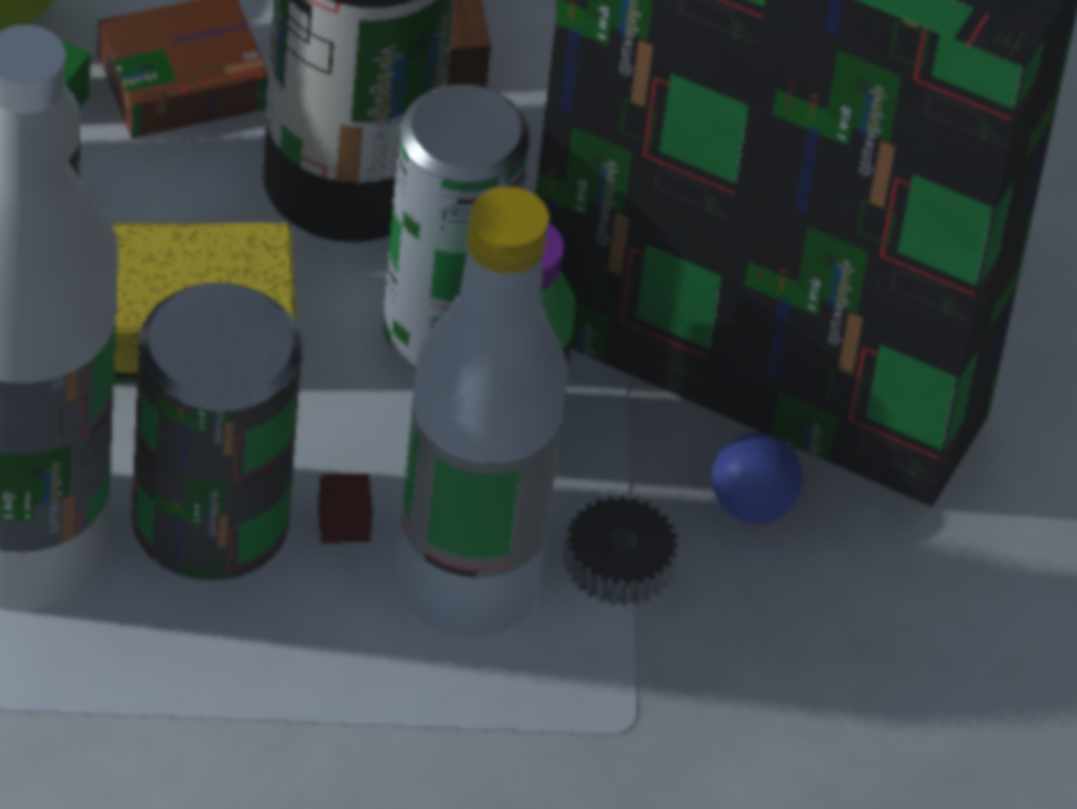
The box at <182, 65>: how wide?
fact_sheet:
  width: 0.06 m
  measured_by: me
0.06 m, as you mentioned.
